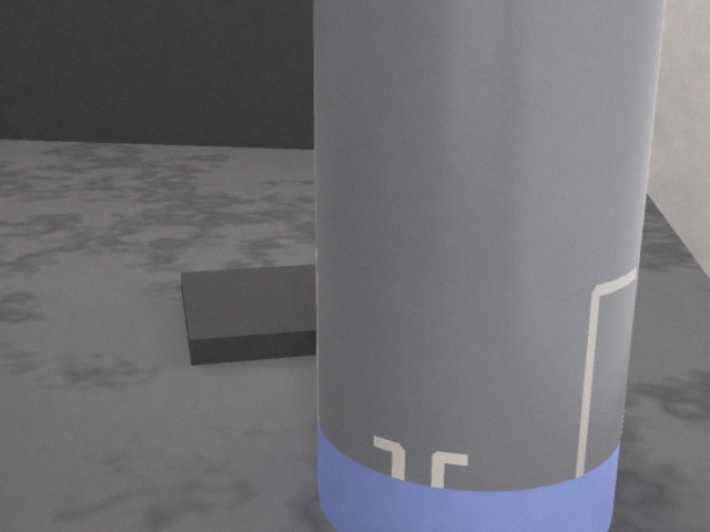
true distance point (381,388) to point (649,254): 20.3 cm
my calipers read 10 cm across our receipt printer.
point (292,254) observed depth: 29.7 cm
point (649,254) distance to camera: 30 cm
